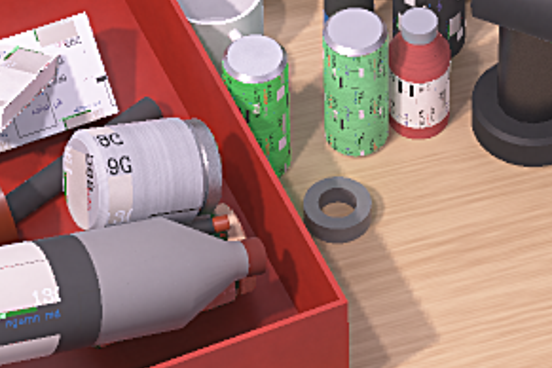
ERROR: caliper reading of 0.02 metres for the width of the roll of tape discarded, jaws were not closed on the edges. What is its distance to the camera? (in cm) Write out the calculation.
Physical span ≈ 5.4 cm
Endpoints: (304, 209), (370, 209)
Span in pixels = 370 − 304 = 66 px
Focal length ≈ 3580 px
Depth = focal length × physical span ÷ span in pixels = 3580 × 5.4 ÷ 66 = 292.9 cm
